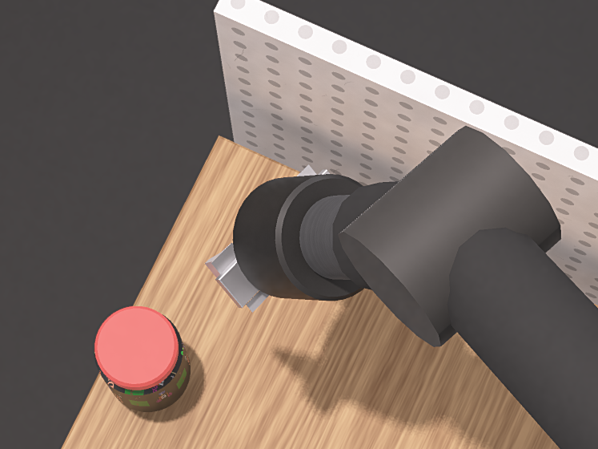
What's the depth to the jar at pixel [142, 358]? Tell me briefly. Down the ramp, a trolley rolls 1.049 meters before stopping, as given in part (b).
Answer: Close to 1.189 meters.
